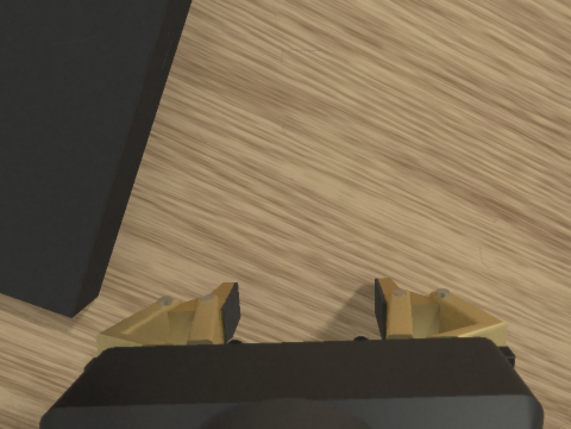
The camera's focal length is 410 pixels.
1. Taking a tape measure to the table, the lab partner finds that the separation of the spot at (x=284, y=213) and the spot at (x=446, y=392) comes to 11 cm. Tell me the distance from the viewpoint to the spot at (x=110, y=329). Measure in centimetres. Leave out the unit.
15
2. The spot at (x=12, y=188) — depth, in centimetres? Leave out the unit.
17
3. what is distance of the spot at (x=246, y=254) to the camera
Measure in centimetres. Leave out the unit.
19.4
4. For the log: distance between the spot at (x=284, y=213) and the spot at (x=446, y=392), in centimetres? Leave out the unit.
11
